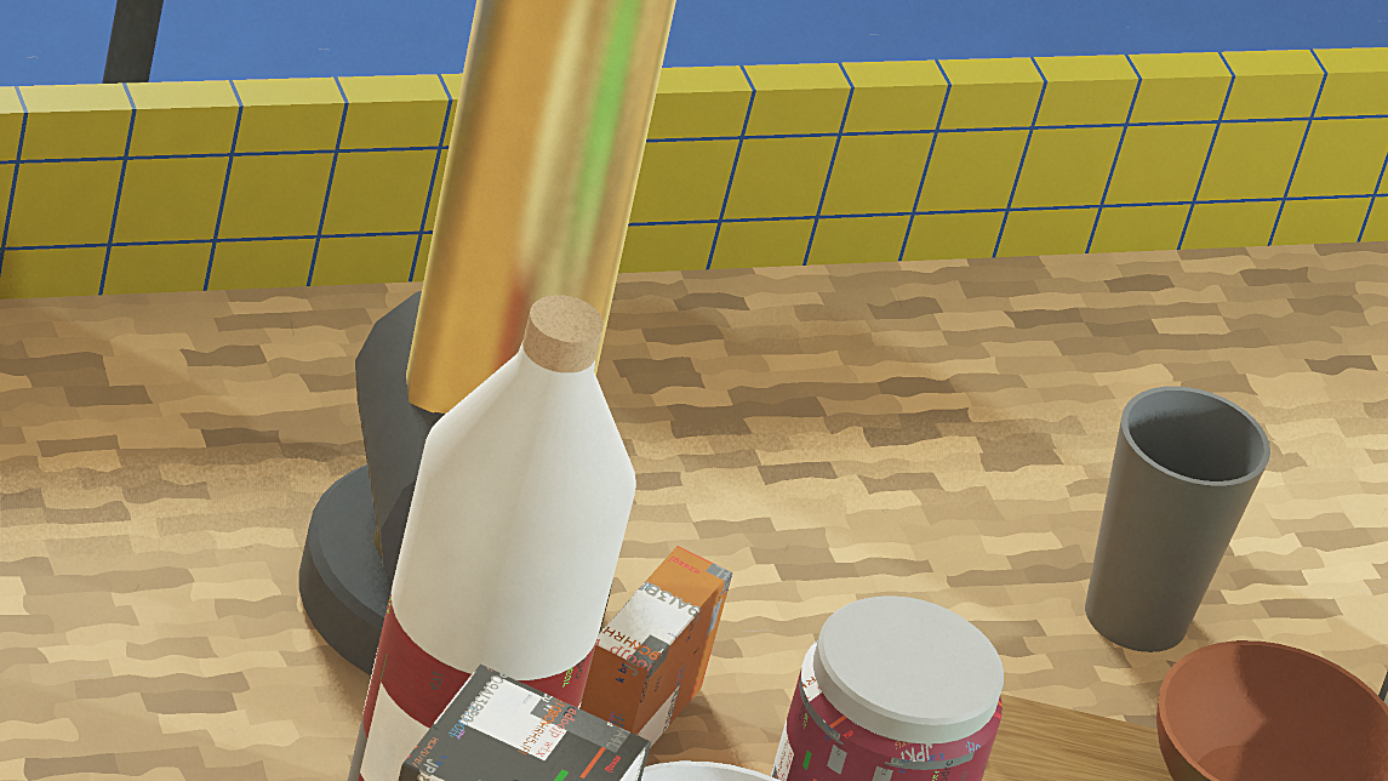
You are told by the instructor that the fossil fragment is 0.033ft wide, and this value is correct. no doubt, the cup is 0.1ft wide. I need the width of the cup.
0.1ft
